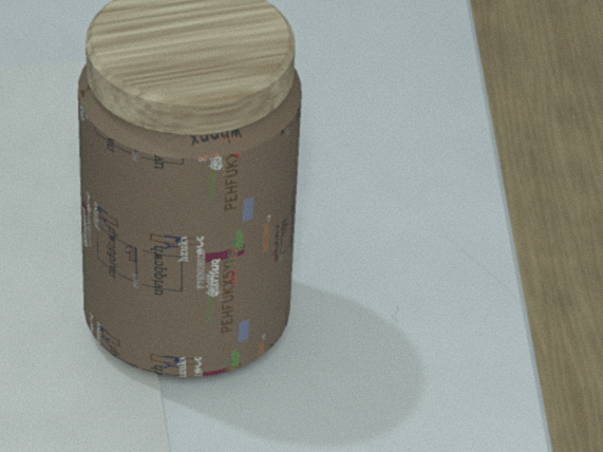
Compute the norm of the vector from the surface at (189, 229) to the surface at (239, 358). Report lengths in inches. 2.4 inches
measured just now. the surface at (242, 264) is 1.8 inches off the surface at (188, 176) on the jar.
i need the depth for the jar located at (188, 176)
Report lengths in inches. 28.5 inches
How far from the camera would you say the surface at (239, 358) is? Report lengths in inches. 30.9 inches
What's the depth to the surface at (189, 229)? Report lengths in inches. 29 inches
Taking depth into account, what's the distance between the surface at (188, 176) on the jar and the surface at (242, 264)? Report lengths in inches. 1.8 inches
